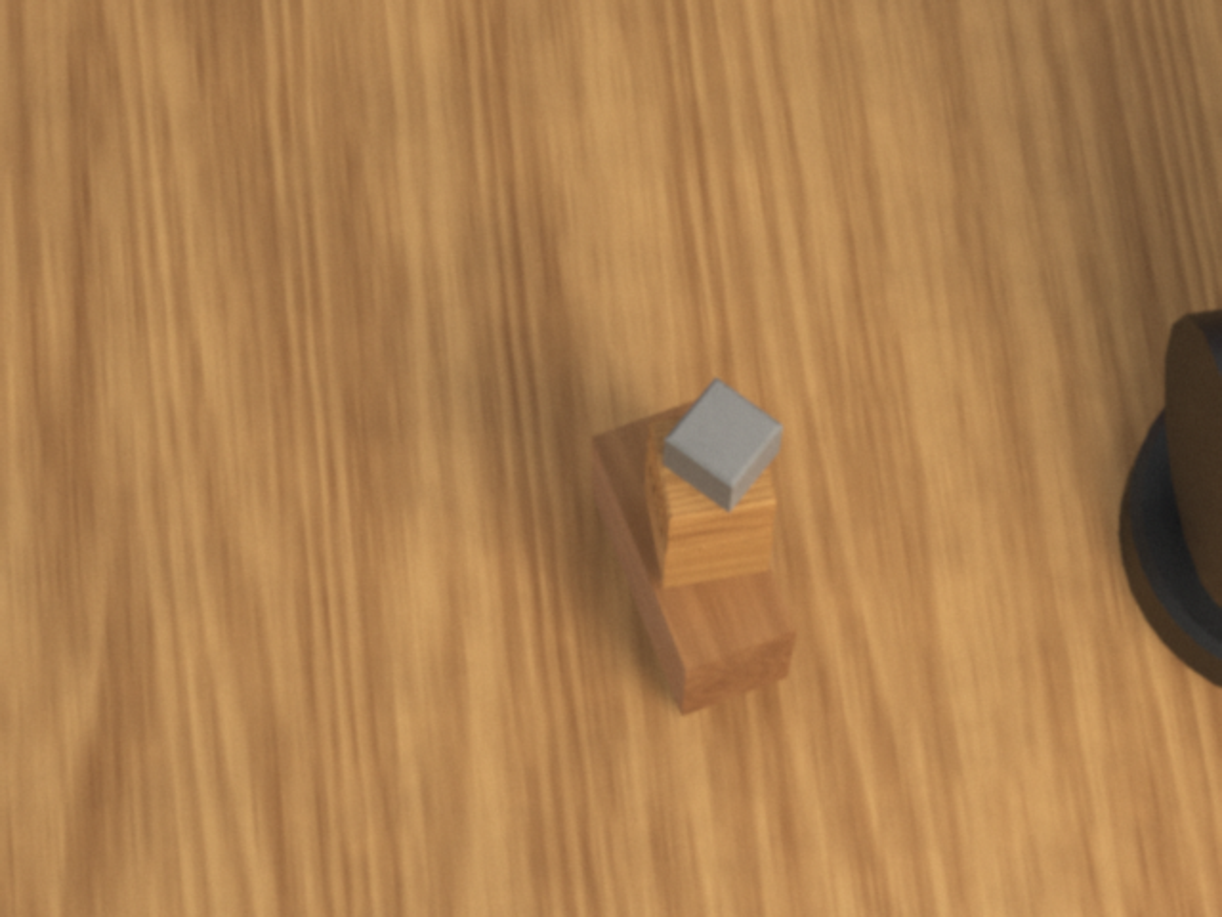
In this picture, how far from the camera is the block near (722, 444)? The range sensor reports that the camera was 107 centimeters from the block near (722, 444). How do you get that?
Depth = 107.0 cm (your figure)
Answer: 107.0 cm
